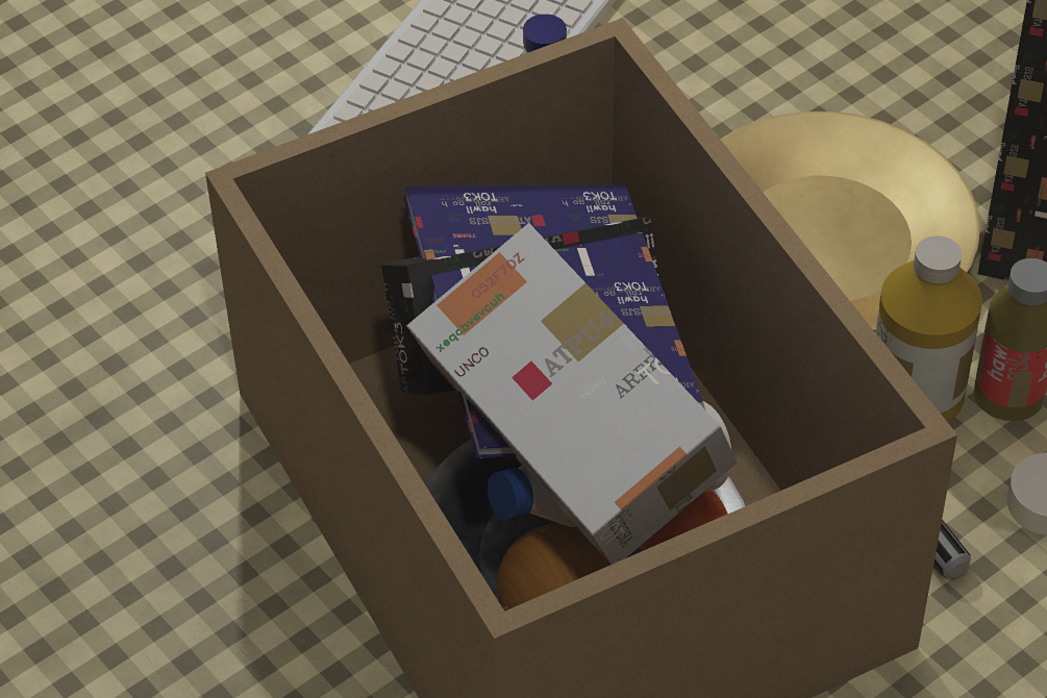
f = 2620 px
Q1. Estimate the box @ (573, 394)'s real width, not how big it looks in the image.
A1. About 0.1m

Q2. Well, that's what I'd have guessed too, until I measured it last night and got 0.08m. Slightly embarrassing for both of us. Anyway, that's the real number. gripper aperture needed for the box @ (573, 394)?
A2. 0.08m

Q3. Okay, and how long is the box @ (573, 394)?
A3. About 0.16m

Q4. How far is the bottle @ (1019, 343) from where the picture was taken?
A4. About 1.41m

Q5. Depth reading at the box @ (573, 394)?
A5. About 1.25m

